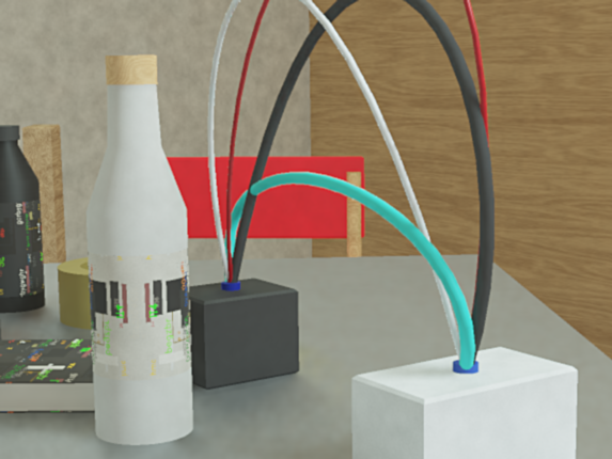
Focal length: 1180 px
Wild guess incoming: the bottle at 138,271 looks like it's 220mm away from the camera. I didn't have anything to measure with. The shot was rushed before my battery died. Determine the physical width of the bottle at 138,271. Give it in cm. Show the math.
Distance ≈ 70.5 cm
Edges: (87, 251), (186, 248)
Span in the image = √((186 − 87)² + (251 − 248)²) = 99 px
Physical span = distance × span in the image ÷ focal length = 70.5 × 99 ÷ 1180 = 5.9 cm
